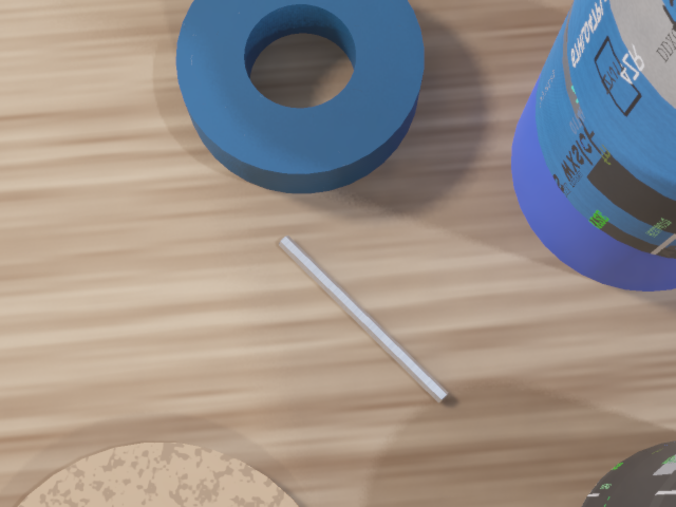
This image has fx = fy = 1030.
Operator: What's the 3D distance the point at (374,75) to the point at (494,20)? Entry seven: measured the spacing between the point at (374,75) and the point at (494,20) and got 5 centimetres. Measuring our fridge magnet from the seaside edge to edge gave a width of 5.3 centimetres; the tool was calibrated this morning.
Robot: 5 centimetres
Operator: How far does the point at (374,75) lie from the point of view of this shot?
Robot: 29.4 centimetres
